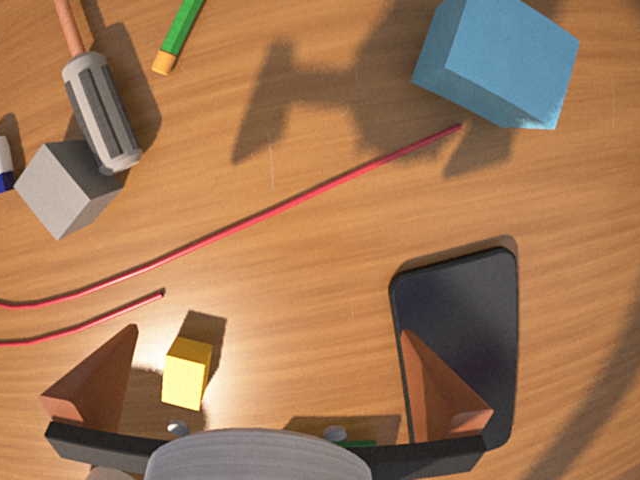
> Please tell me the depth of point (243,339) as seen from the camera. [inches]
7.9 inches
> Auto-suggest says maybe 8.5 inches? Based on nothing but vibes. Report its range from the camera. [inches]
7.9 inches
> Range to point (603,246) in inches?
7.8 inches
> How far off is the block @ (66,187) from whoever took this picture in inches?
5.6 inches
